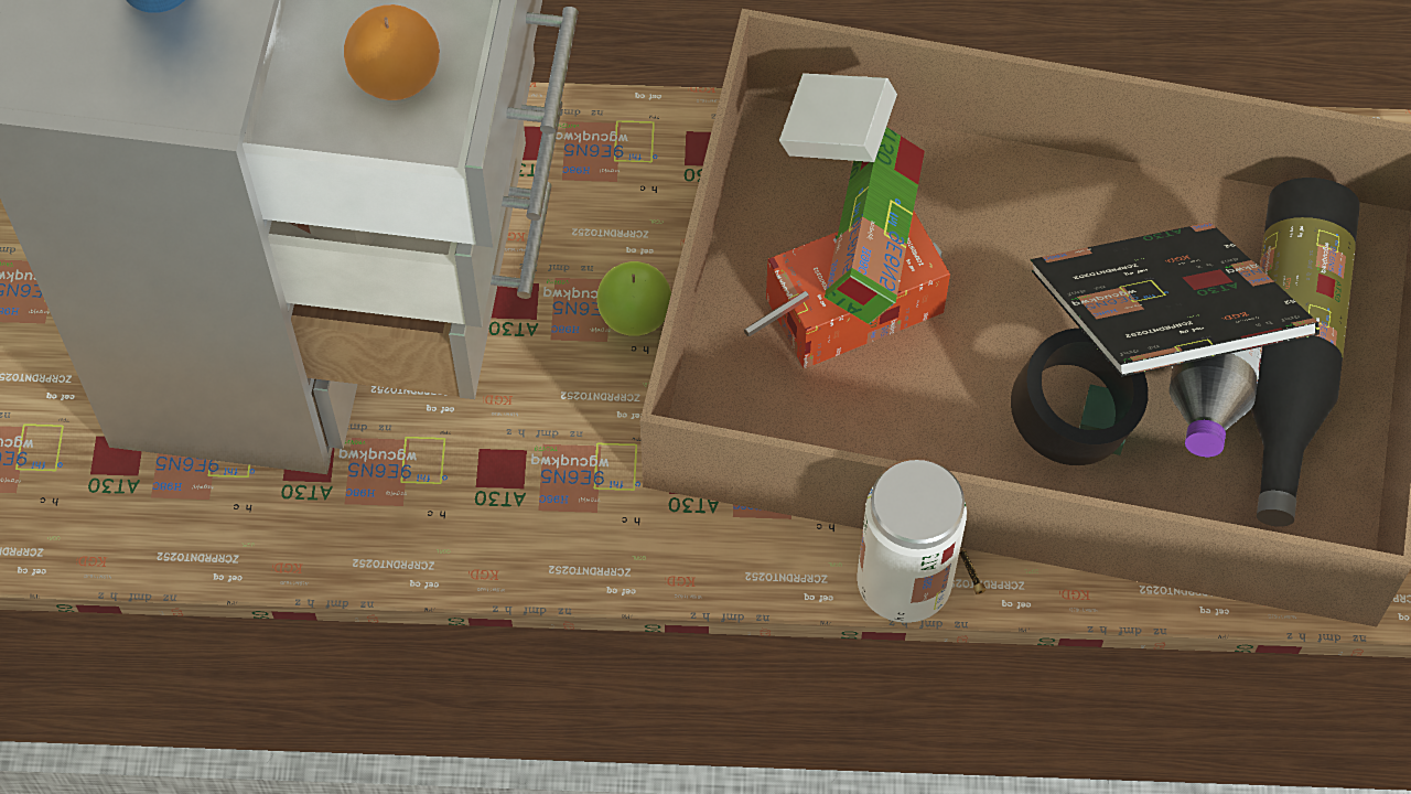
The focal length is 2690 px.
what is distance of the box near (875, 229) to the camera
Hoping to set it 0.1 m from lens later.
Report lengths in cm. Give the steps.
Actual size ≈ 5.7 cm
Edge pixels: (841, 217), (909, 232)
Apparent size = √((909 - 841)² + (232 - 217)²) = 70 px
Distance from the camera = focal length · actual size / apparent size = 2690 · 5.7 / 70 = 219.0 cm
